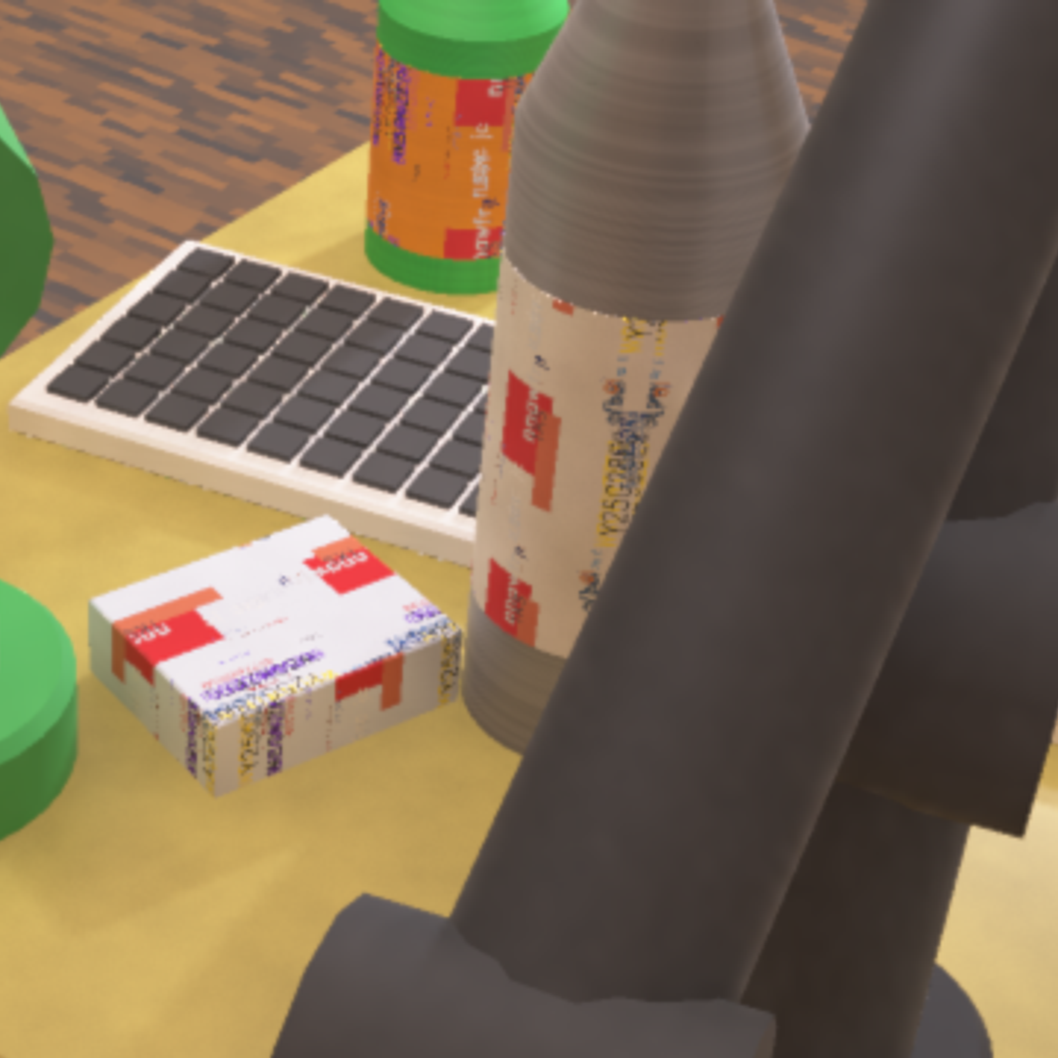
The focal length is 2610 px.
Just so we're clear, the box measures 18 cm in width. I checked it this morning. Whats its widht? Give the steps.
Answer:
Physical size = 18.0 cm (as stated)
No estimate is needed, so the answer is 18.0 cm.
